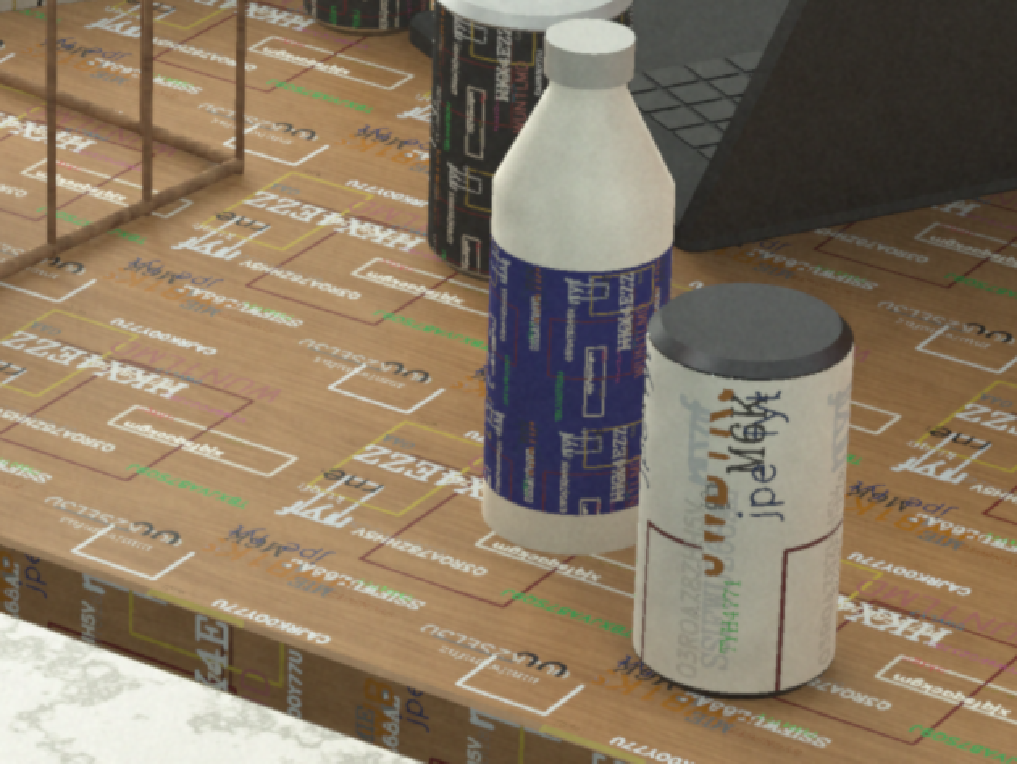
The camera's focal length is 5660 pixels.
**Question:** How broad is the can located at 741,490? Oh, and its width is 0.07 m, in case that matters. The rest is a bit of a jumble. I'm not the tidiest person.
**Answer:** 0.07 m

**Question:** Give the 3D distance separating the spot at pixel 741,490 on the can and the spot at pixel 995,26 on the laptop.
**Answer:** 0.38 m

